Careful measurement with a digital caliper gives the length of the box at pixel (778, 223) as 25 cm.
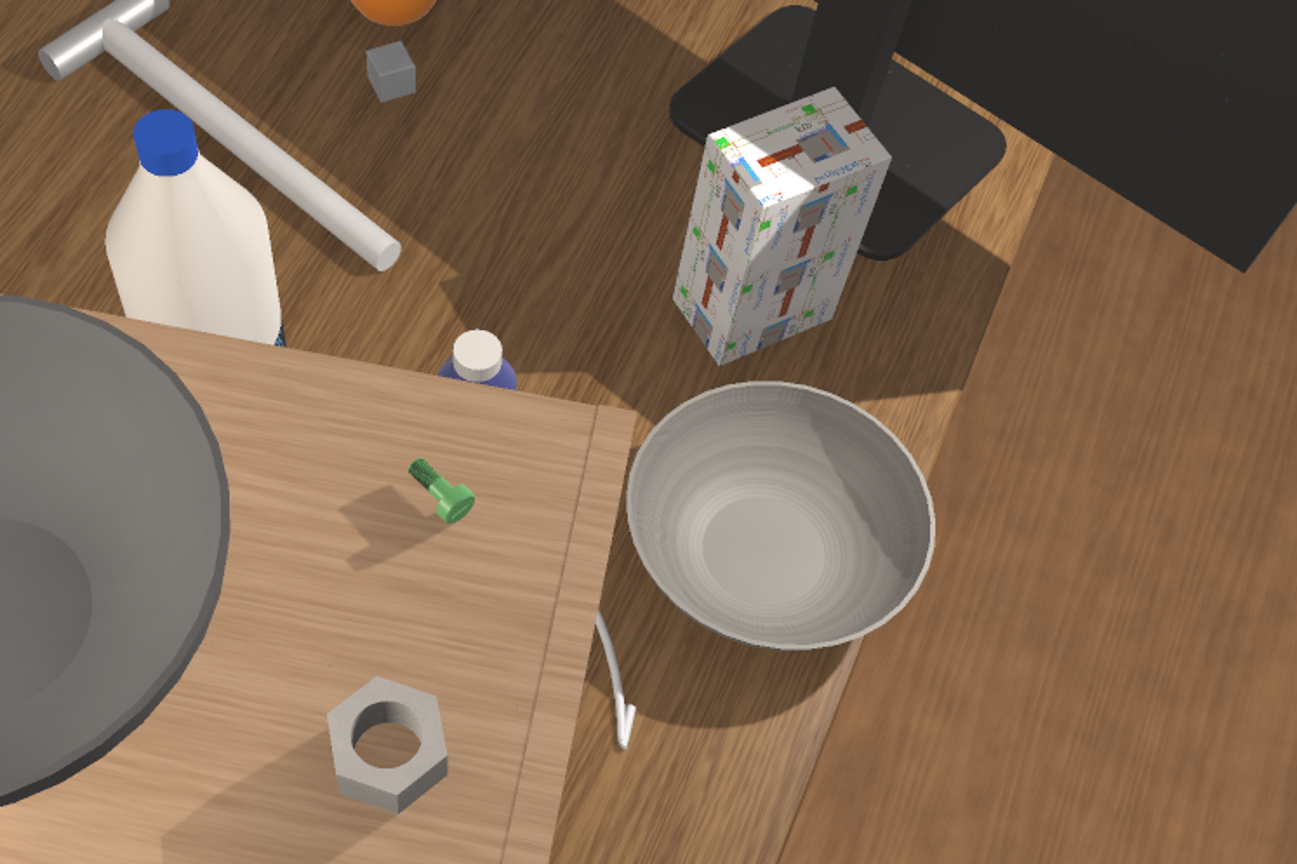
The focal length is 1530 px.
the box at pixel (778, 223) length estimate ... 25 cm.
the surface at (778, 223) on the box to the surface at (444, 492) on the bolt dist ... 60 cm.
